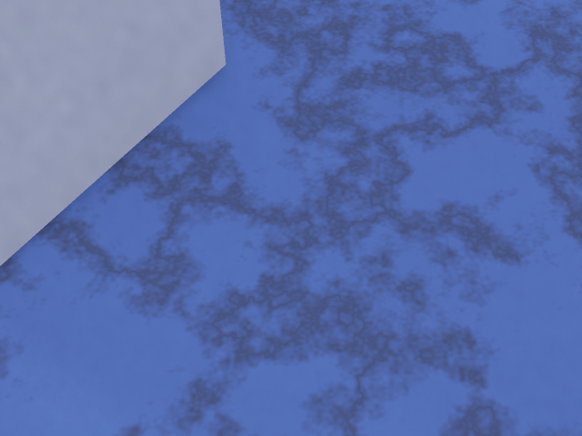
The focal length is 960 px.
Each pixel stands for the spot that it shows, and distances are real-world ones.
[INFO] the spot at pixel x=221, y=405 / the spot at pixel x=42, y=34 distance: 0.121 meters
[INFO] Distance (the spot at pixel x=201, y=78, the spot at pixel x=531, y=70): 0.126 meters
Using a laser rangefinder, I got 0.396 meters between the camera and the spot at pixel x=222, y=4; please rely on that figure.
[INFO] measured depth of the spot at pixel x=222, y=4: 0.396 meters
